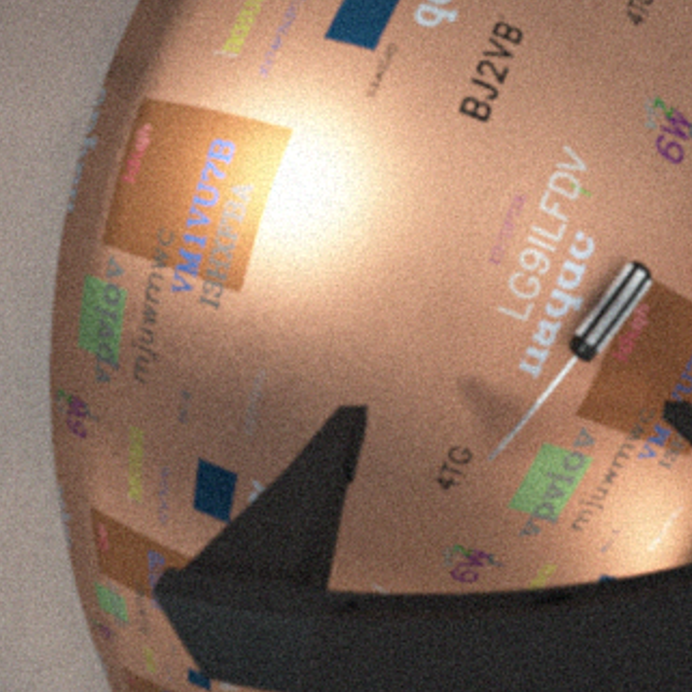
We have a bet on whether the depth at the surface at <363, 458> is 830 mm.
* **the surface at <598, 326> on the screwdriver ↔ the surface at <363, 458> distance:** 157 mm
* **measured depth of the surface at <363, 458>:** 251 mm
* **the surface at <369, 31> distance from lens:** 185 mm
